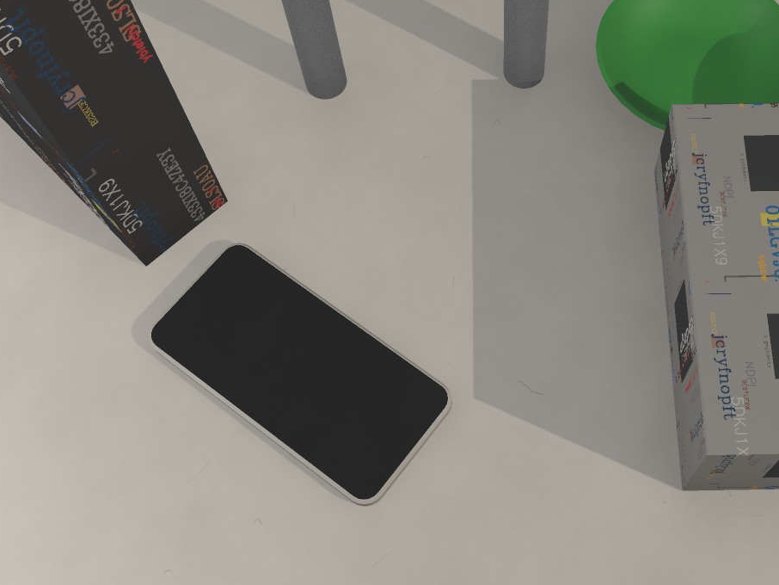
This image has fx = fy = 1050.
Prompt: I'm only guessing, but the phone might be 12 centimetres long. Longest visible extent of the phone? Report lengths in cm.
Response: 15.8

